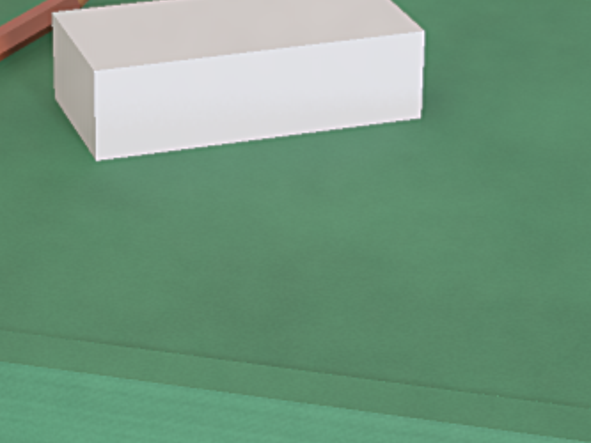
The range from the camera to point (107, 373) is 17.1 inches.
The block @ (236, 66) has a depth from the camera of 20.6 inches.
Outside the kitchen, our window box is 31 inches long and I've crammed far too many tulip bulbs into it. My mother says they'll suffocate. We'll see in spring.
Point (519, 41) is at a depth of 23.2 inches.
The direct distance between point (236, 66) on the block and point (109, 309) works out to 3.4 inches.
